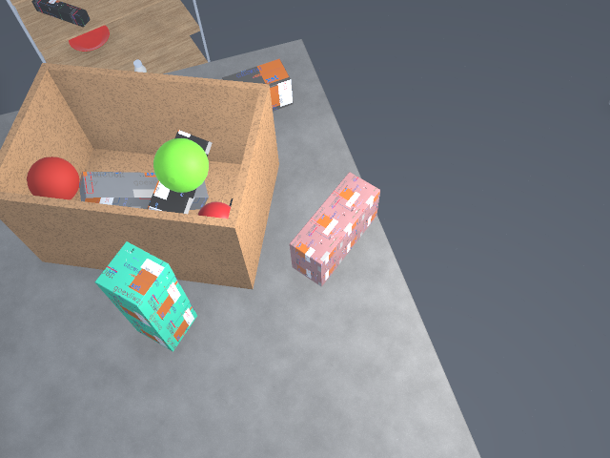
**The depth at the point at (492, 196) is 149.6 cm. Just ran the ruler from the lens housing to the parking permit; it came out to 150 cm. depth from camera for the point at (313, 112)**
85 cm

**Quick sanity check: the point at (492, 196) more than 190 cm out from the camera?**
No

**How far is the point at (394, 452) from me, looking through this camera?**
62.8 cm

